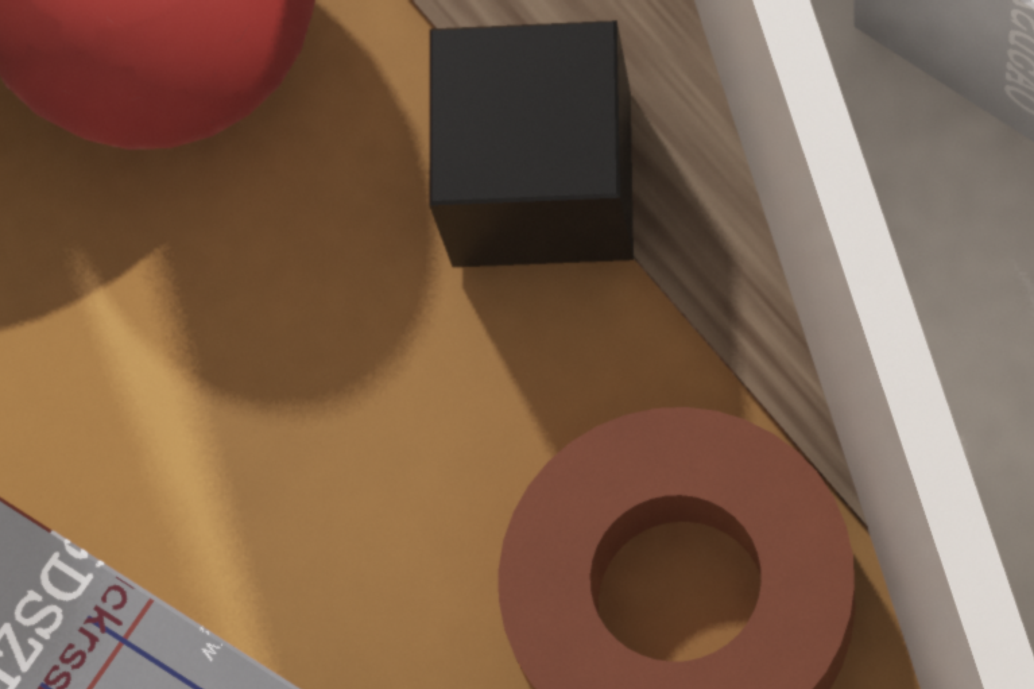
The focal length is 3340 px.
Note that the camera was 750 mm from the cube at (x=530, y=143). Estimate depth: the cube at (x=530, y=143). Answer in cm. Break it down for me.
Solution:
Distance = 75.0 cm, as given
Answer: 75.0 cm
